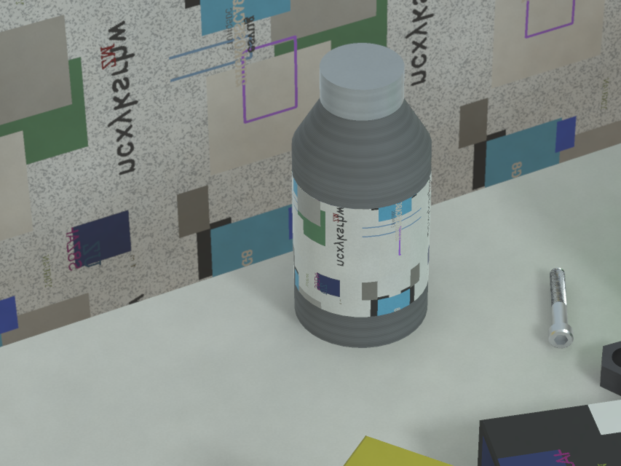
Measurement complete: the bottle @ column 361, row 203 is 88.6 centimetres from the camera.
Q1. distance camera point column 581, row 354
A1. 92.5 centimetres

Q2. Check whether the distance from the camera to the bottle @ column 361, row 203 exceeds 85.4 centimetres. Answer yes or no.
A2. yes

